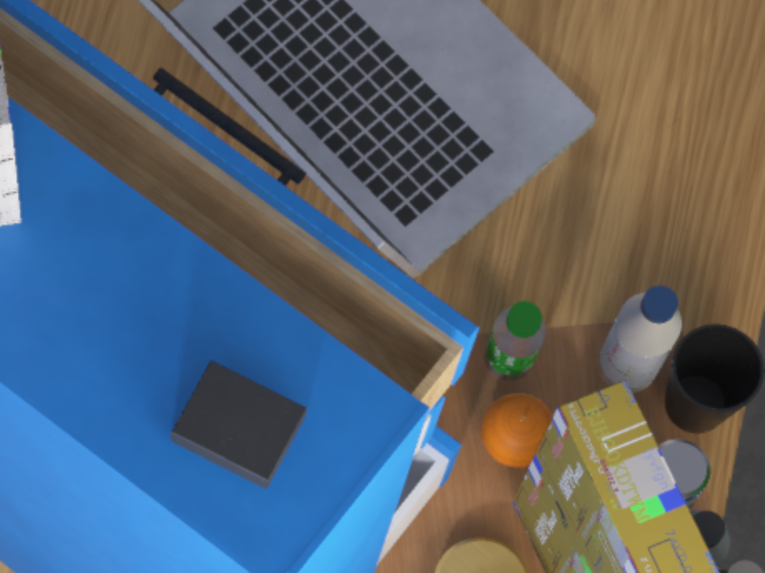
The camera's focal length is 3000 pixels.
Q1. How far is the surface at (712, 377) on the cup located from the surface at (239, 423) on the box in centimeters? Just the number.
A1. 78

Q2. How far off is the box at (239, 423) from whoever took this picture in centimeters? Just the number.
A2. 204

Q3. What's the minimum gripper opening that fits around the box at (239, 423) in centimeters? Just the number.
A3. 8

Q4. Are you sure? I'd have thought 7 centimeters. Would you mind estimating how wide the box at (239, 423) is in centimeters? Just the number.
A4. 8

